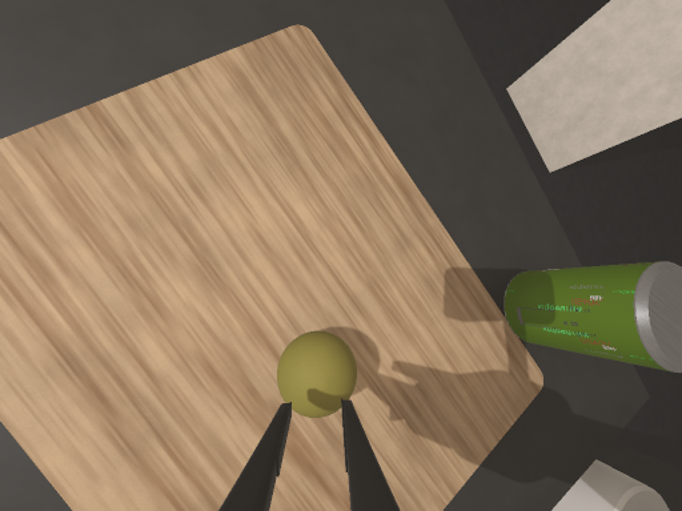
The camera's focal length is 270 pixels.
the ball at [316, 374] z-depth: 0.167 metres.
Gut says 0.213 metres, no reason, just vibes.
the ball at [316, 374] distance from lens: 0.167 metres.
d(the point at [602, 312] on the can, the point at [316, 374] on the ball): 0.204 metres.
